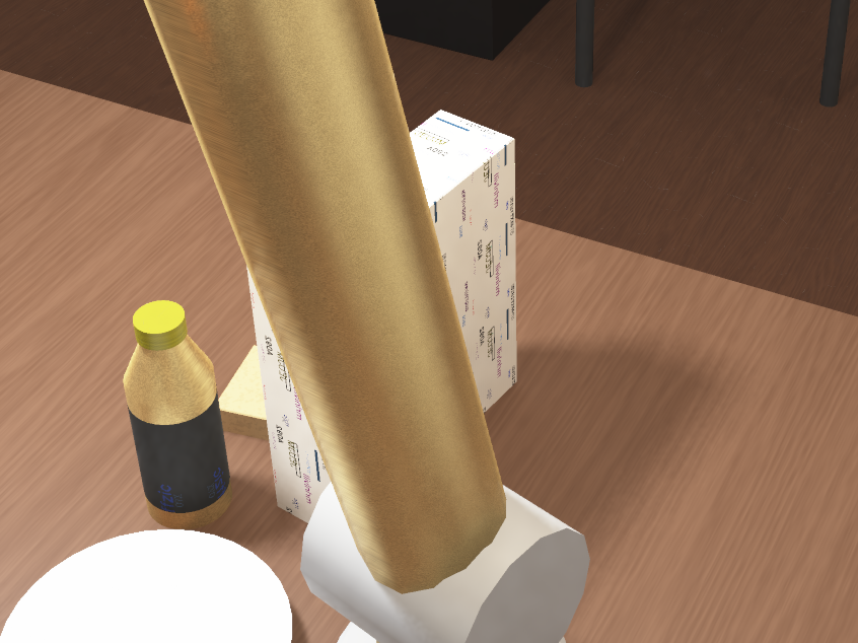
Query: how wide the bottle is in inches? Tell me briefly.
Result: Edge to edge, the bottle spans 2.1 in.
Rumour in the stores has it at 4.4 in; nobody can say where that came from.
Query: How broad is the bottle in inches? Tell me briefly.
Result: The true width of the bottle is 2.1 in.
